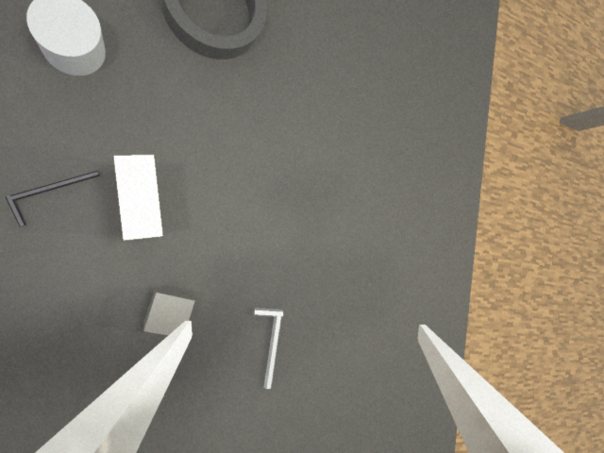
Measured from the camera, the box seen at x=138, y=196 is 26.3 centimetres away.
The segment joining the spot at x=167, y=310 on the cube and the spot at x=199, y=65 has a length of 24.1 centimetres.
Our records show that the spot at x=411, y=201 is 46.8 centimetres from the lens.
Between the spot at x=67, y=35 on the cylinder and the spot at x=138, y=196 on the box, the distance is 14.6 centimetres.
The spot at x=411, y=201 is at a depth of 46.8 centimetres.
